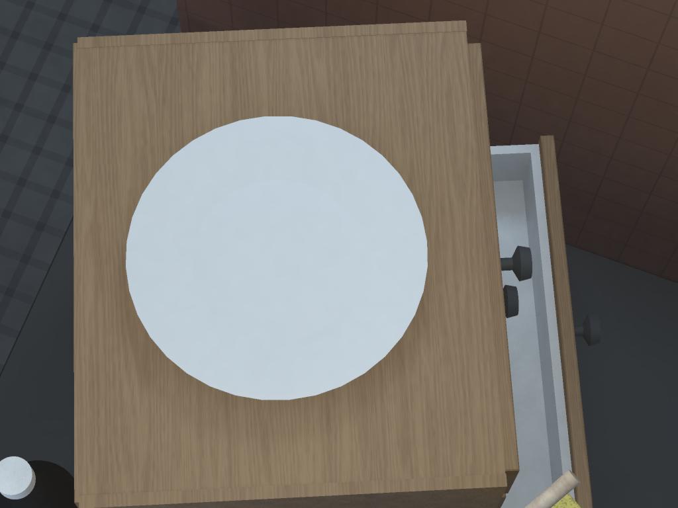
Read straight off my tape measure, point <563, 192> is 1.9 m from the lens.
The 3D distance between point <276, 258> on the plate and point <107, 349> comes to 0.14 m.
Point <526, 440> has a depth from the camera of 1.5 m.
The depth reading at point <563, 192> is 1.9 m.
